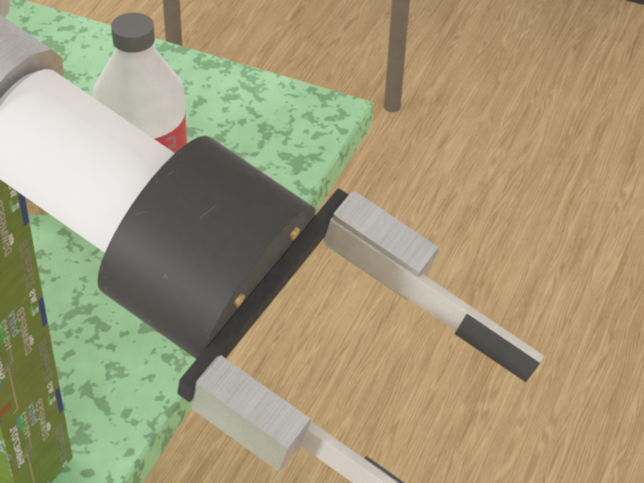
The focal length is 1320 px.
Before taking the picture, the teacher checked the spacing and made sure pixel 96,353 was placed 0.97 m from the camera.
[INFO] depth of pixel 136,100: 0.945 m
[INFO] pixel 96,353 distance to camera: 0.97 m
